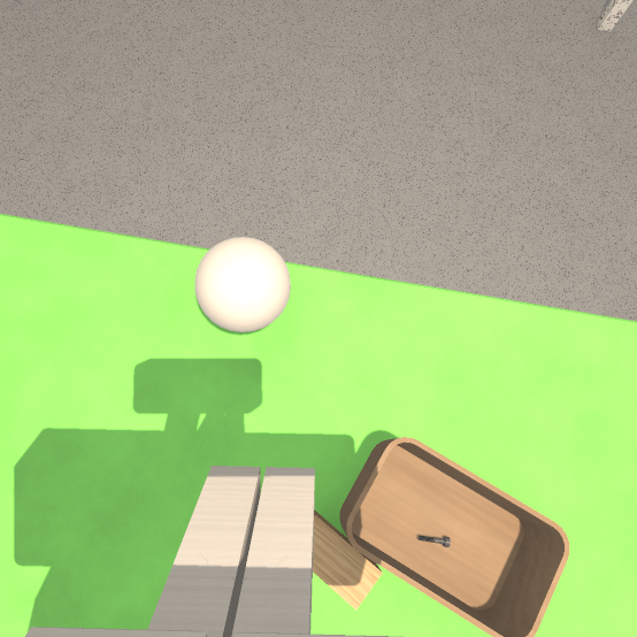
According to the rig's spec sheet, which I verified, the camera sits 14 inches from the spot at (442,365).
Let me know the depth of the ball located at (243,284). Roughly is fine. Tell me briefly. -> 12 inches from the camera.
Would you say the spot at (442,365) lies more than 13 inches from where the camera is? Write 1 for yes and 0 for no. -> 1
